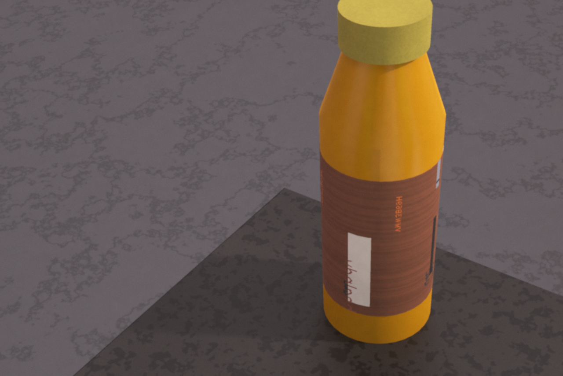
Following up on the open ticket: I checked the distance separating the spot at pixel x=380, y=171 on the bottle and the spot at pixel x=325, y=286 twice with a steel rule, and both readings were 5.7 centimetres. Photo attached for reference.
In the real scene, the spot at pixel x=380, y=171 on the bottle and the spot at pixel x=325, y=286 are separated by 5.7 centimetres, point to point.
